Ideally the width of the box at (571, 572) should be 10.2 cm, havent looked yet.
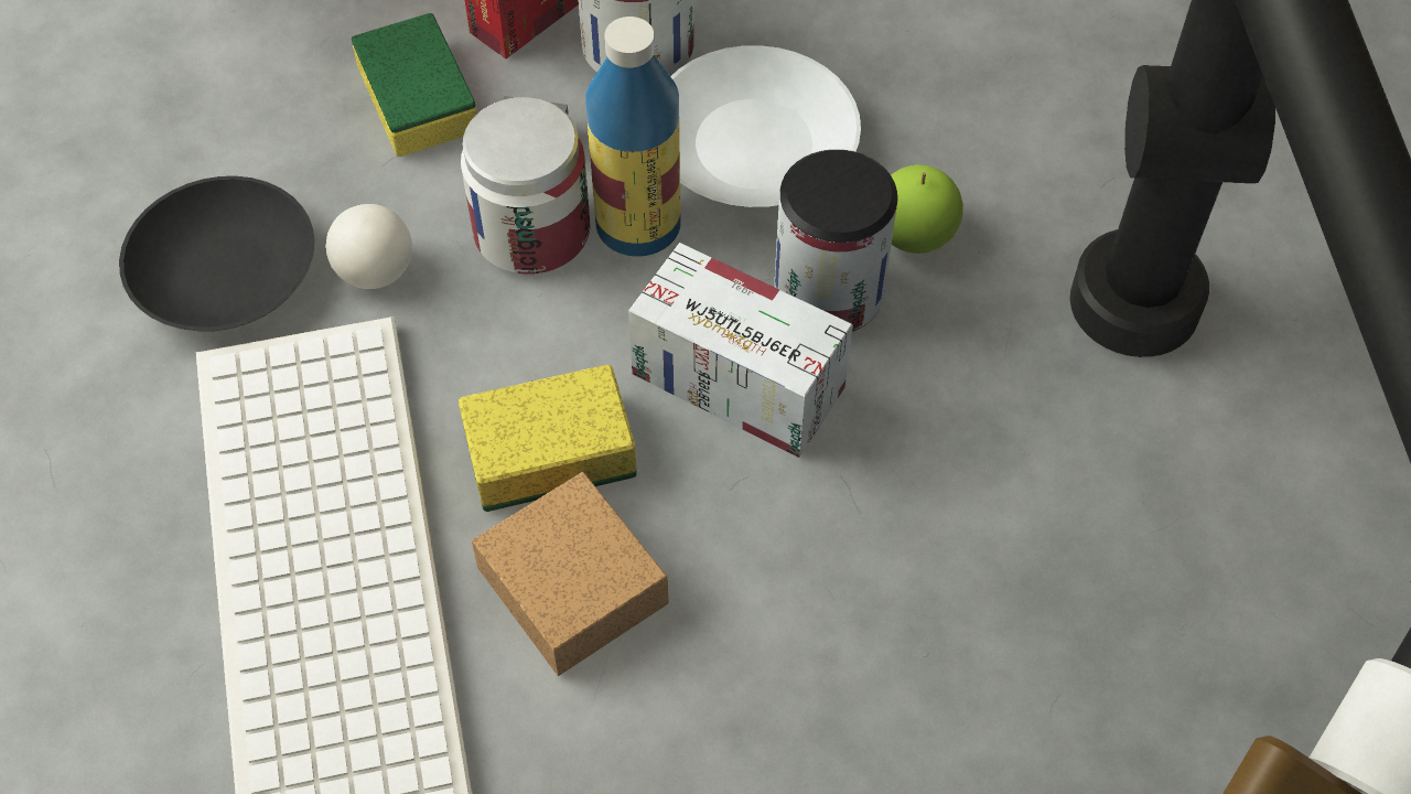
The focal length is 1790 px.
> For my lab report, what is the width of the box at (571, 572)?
Maybe 8.5 cm.
